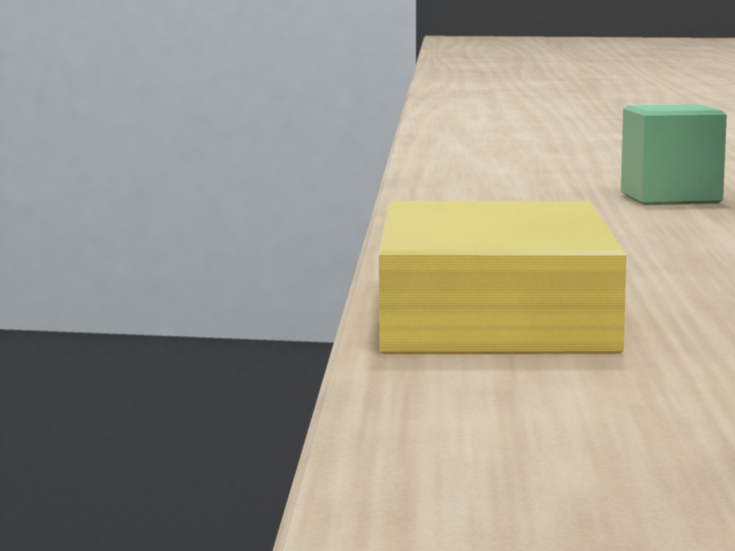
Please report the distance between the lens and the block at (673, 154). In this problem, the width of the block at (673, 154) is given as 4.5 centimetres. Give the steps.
Real size ≈ 4.5 cm (from the question)
Endpoints: (621, 154), (724, 154)
Apparent size = 724 - 621 = 103 px
Focal length ≈ 1450 px
Distance = focal length * real size / apparent size = 1450 * 4.5 / 103 = 63.3 cm
